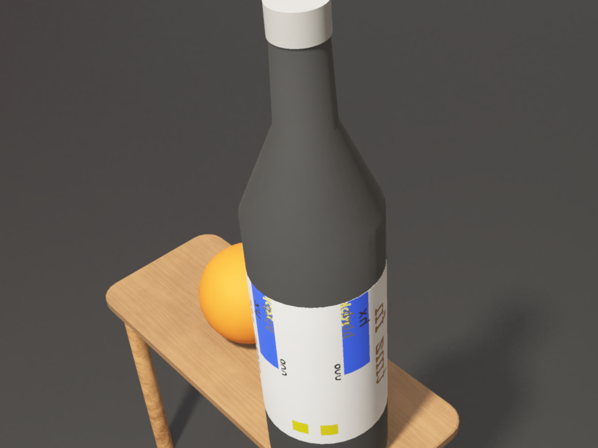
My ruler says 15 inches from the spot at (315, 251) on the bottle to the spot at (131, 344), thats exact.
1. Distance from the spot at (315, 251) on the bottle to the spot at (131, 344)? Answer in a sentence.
It comes to 15 inches.
